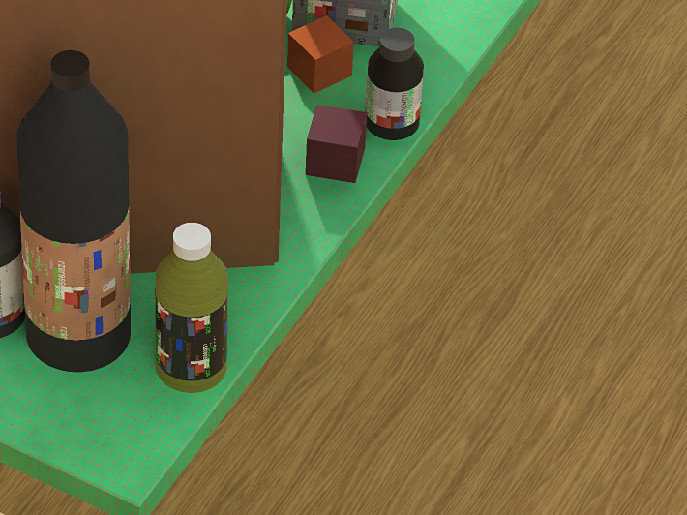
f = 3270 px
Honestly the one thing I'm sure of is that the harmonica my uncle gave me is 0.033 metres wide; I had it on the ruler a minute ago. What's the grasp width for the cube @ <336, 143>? 0.05 metres
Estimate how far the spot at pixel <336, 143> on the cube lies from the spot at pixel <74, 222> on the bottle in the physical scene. 0.34 metres
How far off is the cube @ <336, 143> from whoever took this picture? 2.83 metres
